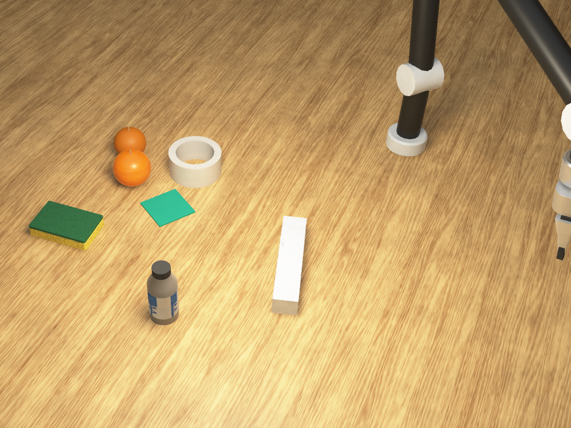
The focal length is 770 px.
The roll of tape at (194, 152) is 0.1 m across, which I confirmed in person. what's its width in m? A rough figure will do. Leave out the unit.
0.1

